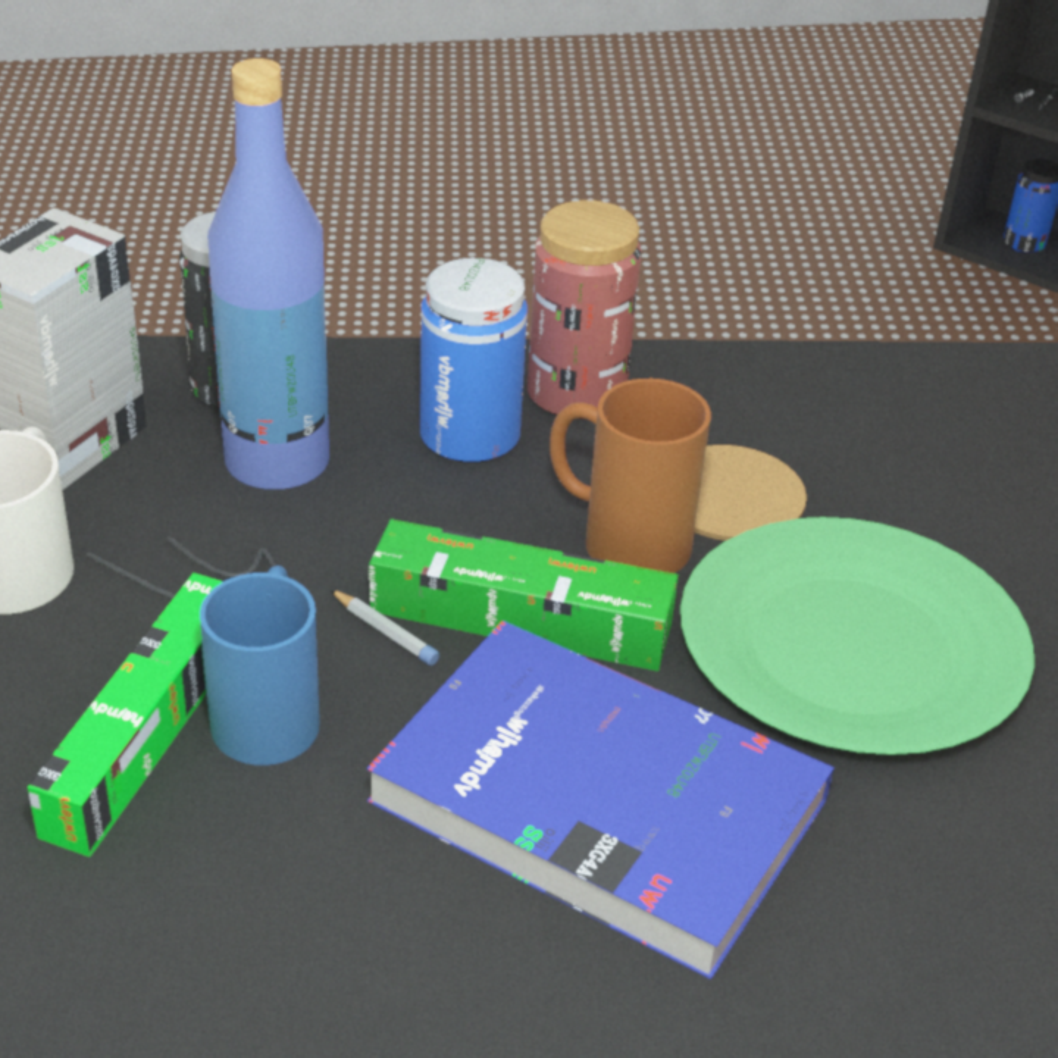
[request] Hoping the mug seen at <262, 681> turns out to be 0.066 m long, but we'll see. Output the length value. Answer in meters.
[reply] Approx. 0.113 m
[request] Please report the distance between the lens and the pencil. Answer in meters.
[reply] Approx. 1.131 m
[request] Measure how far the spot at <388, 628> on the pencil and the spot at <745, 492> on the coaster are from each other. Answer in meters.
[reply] Approx. 0.288 m
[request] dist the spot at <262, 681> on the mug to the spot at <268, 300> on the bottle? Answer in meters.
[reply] Approx. 0.277 m
